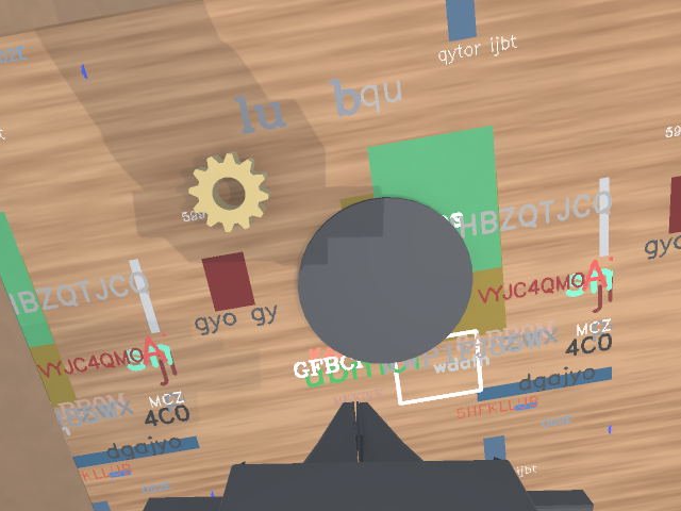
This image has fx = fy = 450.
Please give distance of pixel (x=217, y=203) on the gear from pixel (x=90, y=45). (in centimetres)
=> about 9.7 centimetres
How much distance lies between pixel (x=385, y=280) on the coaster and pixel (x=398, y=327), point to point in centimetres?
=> about 3 centimetres
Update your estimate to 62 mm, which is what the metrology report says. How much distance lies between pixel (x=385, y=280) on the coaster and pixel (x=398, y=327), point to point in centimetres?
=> 6.2 centimetres
